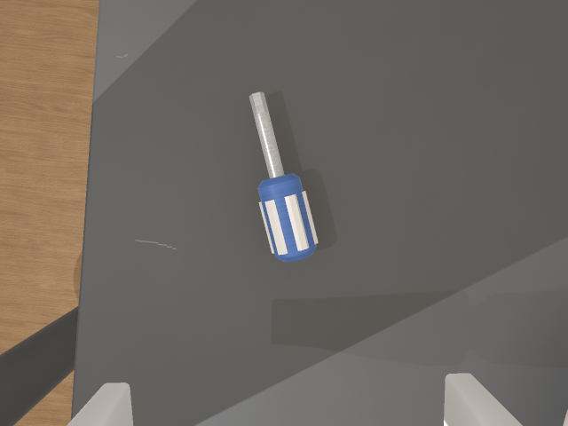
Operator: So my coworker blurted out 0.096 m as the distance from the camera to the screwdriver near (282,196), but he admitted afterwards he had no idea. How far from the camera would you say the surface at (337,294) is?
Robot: About 0.209 m.
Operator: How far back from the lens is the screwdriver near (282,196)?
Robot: Close to 0.182 m.
